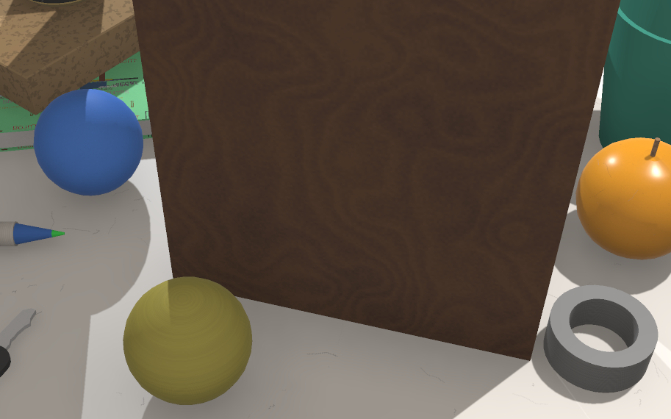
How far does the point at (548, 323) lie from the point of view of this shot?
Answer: 0.462 m
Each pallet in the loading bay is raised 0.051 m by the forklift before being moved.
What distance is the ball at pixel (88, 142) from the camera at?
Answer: 0.503 m
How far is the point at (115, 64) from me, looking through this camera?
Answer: 0.603 m
